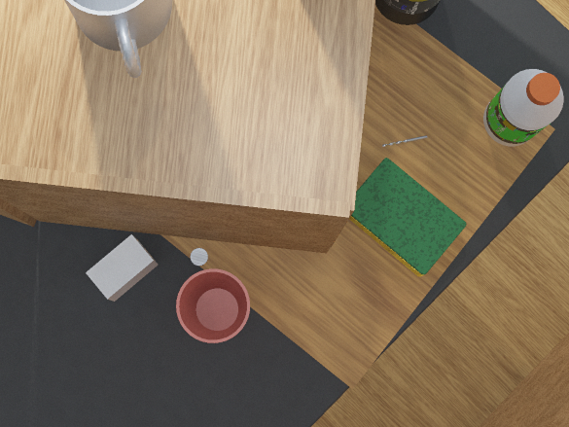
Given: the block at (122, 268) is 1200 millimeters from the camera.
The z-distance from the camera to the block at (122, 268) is 1200 millimeters.
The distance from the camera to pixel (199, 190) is 930 millimeters.
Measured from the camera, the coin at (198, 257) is 1258 millimeters away.
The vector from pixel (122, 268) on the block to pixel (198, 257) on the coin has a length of 102 millimeters.
